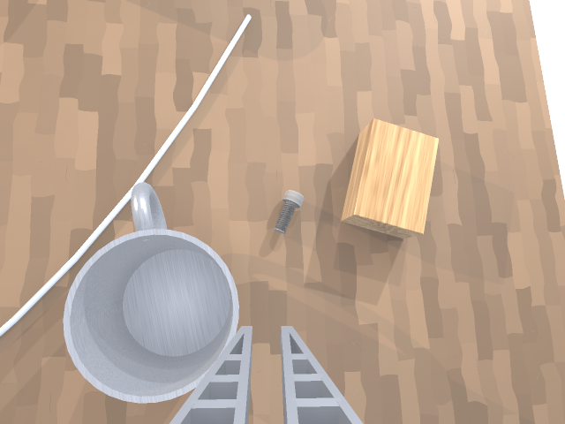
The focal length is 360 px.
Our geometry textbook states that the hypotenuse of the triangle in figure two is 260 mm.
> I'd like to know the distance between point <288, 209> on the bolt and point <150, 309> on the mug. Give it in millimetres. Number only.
127
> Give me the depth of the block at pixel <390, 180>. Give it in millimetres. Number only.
285
